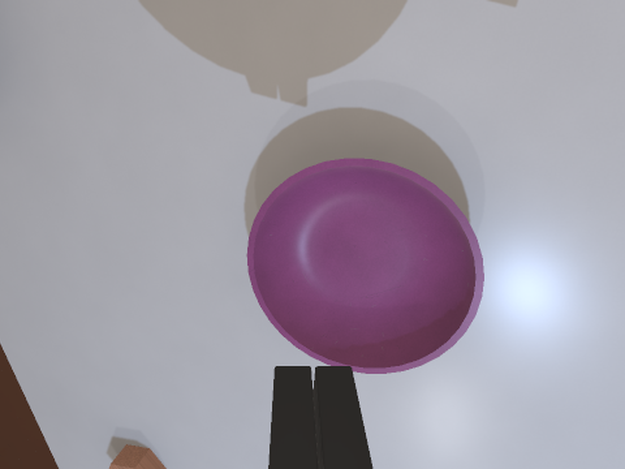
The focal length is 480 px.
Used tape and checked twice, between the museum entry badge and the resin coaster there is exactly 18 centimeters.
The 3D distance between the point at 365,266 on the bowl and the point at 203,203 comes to 8 centimeters.
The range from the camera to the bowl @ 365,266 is 22 centimeters.
